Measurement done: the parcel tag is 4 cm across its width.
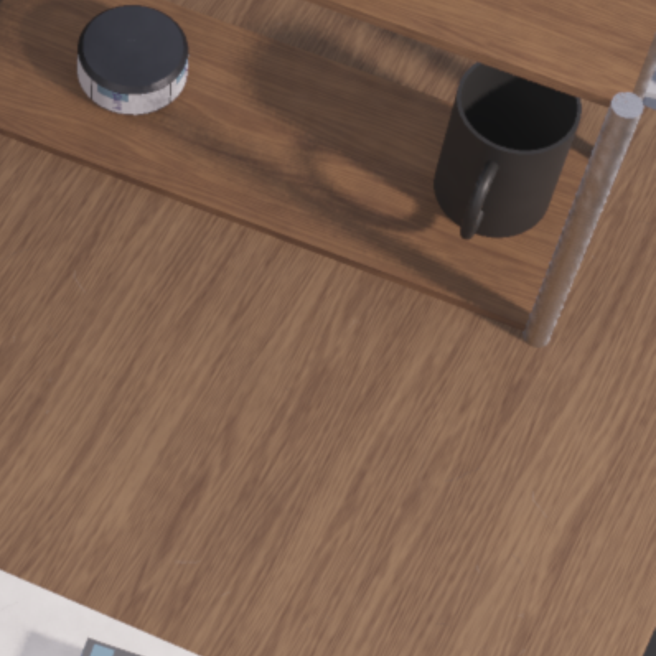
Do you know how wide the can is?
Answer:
approx. 8 cm
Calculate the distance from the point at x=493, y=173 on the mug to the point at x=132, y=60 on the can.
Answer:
approx. 29 cm
